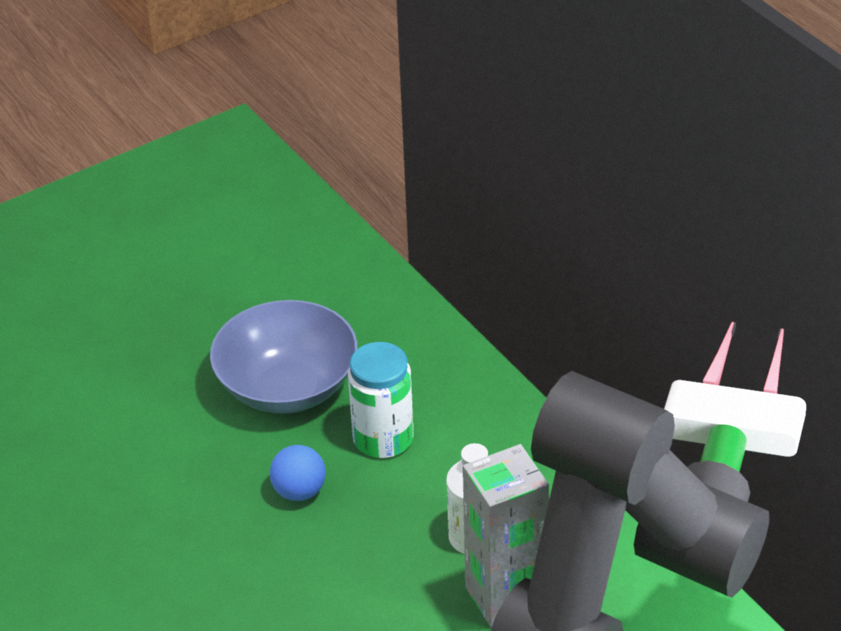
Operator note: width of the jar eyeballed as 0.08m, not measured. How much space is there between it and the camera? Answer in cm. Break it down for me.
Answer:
Real size ~ 7.4 cm
Endpoints: (350, 401), (411, 398)
Size in pixels = sqrt((411 - 350)**2 + (401 - 398)**2) = 61 px
Focal length ~ 1990 px
Depth = focal length * real size / size in pixels = 1990 * 7.4 / 61 = 241.4 cm
